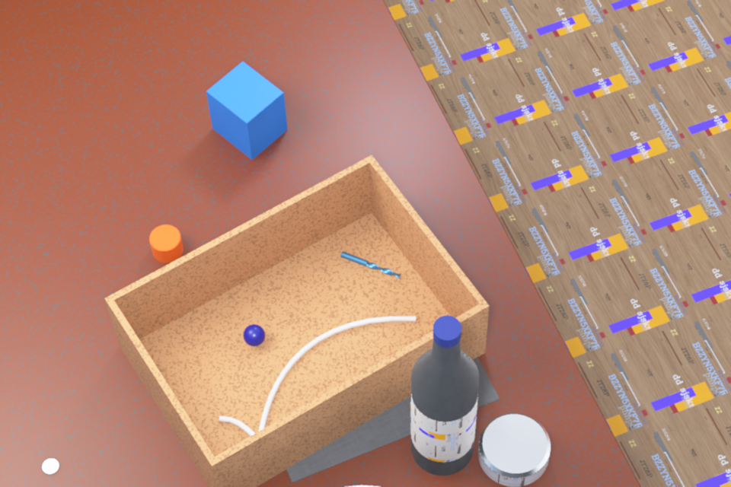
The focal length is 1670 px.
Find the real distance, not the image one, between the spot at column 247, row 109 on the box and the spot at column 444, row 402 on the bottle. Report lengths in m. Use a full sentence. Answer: The direct distance between the spot at column 247, row 109 on the box and the spot at column 444, row 402 on the bottle works out to 0.55 meters.
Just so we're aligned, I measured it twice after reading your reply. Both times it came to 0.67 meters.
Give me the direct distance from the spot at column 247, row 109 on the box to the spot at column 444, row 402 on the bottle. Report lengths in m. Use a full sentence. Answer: The segment joining the spot at column 247, row 109 on the box and the spot at column 444, row 402 on the bottle has a length of 0.67 meters.
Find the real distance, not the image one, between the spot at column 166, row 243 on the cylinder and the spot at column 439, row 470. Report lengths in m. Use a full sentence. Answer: The direct distance between the spot at column 166, row 243 on the cylinder and the spot at column 439, row 470 works out to 0.57 meters.
